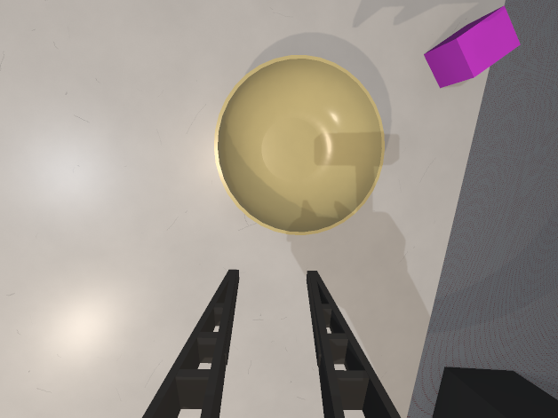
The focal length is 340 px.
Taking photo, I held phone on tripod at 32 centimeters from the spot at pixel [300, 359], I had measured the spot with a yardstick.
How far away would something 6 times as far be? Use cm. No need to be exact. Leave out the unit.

192

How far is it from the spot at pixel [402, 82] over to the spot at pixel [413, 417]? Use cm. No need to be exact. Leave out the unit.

142

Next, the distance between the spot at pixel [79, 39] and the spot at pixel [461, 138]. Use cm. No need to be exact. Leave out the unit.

33

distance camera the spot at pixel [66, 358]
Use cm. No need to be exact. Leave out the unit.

27

